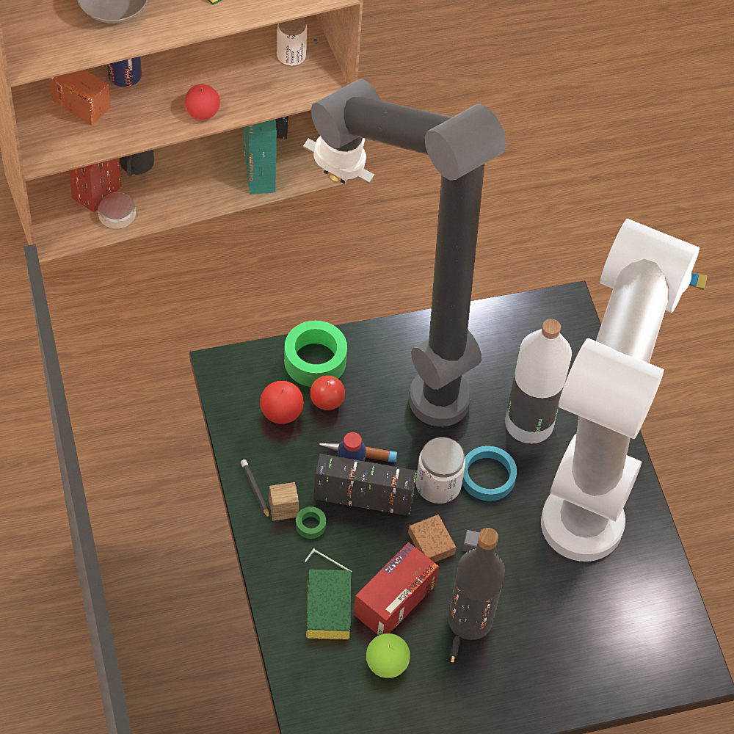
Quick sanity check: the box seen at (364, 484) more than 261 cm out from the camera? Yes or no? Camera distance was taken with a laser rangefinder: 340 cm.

yes

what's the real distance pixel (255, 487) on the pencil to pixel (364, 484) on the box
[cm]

20

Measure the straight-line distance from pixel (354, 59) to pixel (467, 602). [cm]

153

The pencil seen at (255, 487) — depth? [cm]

347

